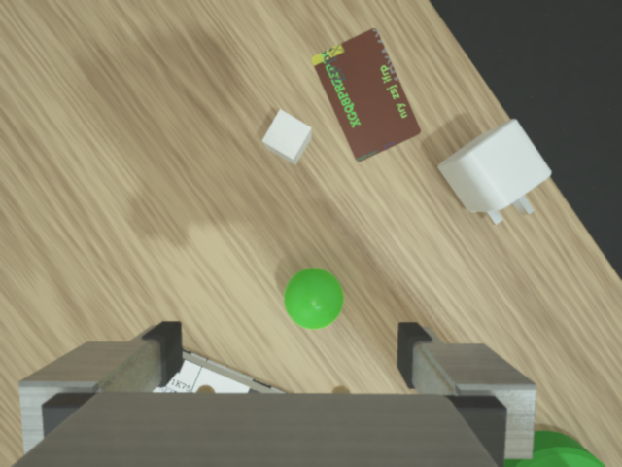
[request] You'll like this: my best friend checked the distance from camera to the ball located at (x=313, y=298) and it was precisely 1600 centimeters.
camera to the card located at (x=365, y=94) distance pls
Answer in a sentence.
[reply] That's 22.3 centimeters.
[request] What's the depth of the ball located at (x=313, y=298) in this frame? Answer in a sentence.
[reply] That 1600 centimeters doesn't fit this picture. I'd estimate 18.9 centimeters.
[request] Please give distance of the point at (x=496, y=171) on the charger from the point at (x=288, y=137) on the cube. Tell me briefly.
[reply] Around 13.5 centimeters.
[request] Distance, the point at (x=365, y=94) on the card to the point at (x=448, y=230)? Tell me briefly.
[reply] About 12.1 centimeters apart.
